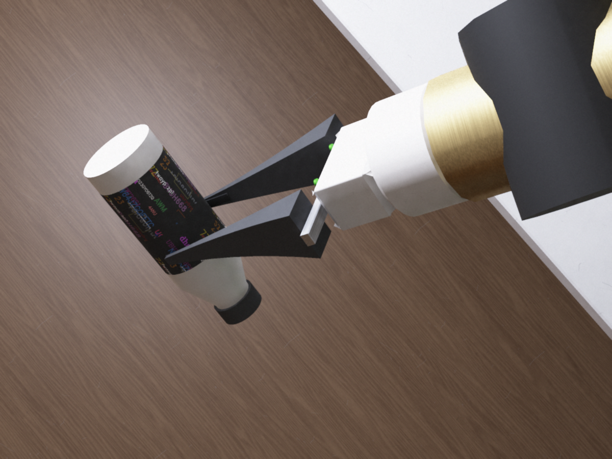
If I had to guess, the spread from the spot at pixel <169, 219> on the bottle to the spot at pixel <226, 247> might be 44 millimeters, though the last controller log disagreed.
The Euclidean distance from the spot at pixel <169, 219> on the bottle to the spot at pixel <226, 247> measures 45 millimeters.
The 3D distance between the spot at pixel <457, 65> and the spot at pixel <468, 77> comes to 414 millimeters.
